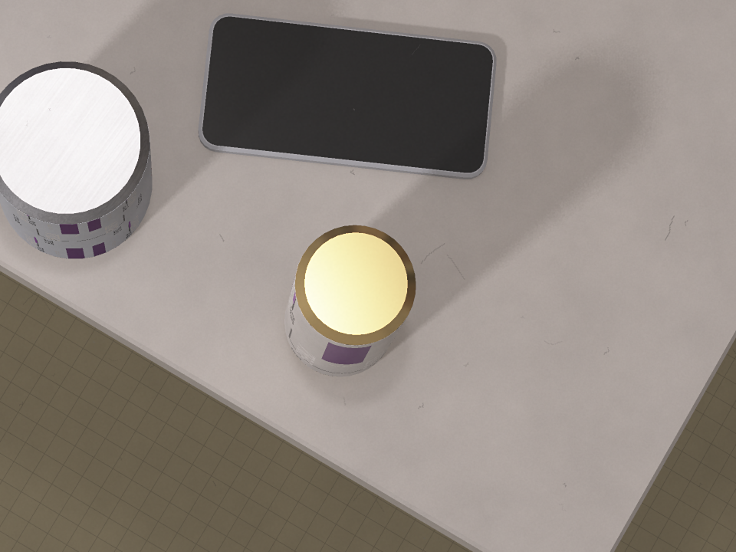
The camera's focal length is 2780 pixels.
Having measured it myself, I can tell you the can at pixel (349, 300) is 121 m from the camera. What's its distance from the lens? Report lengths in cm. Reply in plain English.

About 121 centimetres, going by the photo. Is 121 m a typo?

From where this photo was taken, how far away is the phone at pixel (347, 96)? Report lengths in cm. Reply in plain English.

135 centimetres from the camera.

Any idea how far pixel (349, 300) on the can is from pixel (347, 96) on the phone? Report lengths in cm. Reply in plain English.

Close to 17 centimetres.

